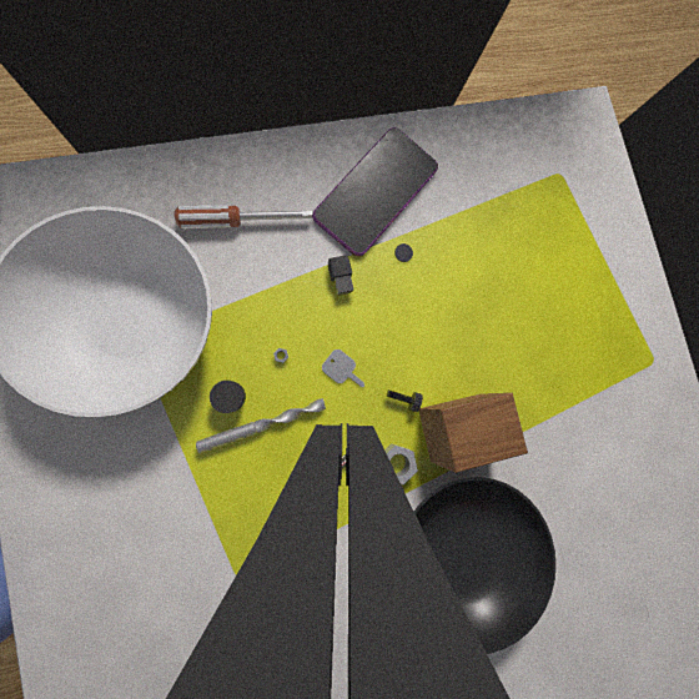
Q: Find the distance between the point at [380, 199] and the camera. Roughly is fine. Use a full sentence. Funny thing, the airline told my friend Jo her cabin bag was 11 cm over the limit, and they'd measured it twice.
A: The point at [380, 199] has a depth from the camera of 44 cm.
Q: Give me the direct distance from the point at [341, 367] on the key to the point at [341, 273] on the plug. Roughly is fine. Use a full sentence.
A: The point at [341, 367] on the key and the point at [341, 273] on the plug are 9 cm apart.
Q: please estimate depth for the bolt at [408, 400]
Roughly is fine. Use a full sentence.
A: The bolt at [408, 400] is at a depth of 41 cm.
